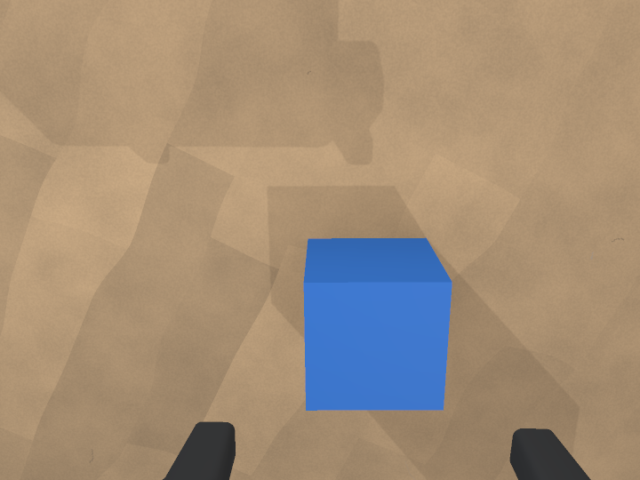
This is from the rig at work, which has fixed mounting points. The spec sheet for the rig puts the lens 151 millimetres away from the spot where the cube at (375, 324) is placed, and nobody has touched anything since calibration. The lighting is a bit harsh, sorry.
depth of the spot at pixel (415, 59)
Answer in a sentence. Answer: The distance between the lens and the spot at pixel (415, 59) is 168 millimetres.
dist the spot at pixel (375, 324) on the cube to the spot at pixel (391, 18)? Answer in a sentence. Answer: Between the spot at pixel (375, 324) on the cube and the spot at pixel (391, 18), the distance is 90 millimetres.
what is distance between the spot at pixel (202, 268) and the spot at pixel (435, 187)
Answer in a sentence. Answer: In the real scene, the spot at pixel (202, 268) and the spot at pixel (435, 187) are separated by 82 millimetres, point to point.
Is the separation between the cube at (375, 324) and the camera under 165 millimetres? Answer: yes
